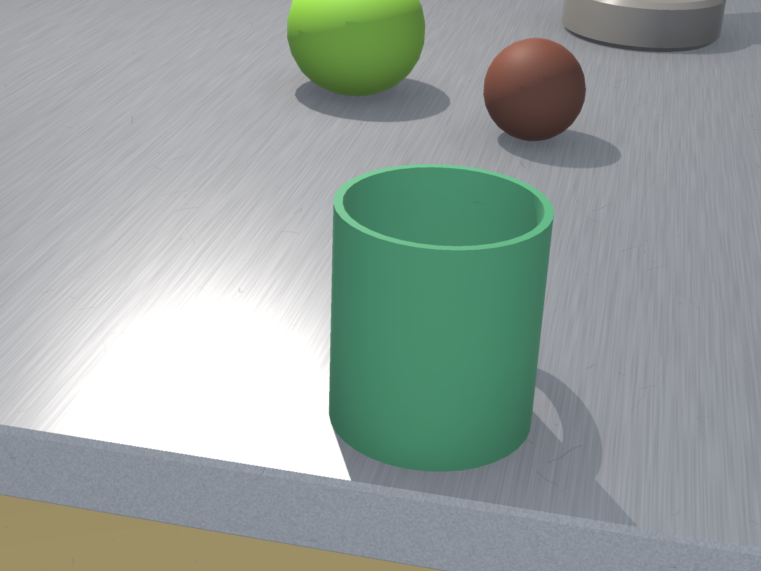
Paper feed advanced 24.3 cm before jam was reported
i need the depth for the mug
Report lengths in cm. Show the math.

True size ≈ 6.9 cm
Opposite edges: (331, 306), (541, 329)
Size in pixels = sqrt((541 - 331)^2 + (329 - 306)^2) = 211 px
Focal length ≈ 1230 px
Depth = focal length * true size / size in pixels = 1230 * 6.9 / 211 = 40.2 cm
